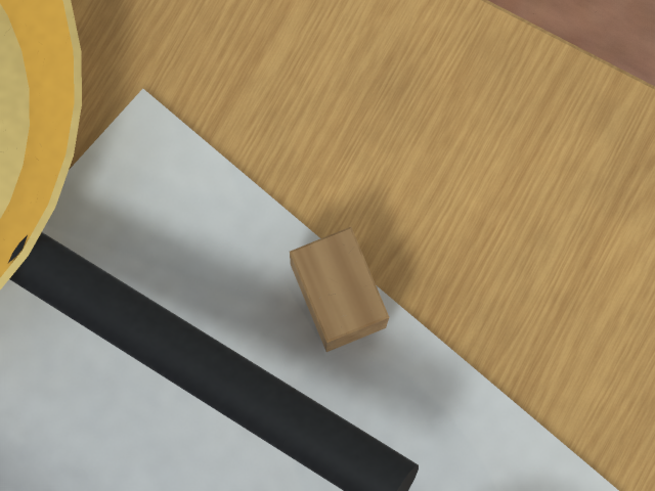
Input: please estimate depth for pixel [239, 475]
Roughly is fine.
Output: about 66 centimetres
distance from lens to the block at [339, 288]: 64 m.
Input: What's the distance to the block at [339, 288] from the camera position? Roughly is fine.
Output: It looks closer to 64 centimetres, so I'd double-check that 64 m.
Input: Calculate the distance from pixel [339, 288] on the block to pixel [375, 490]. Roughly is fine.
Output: about 9 centimetres
